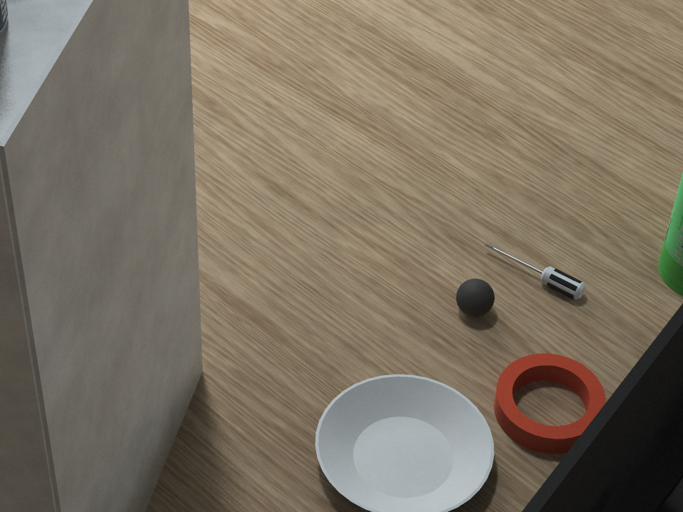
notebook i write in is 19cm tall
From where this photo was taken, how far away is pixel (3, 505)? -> around 118.1cm
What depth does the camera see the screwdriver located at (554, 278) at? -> around 164.1cm
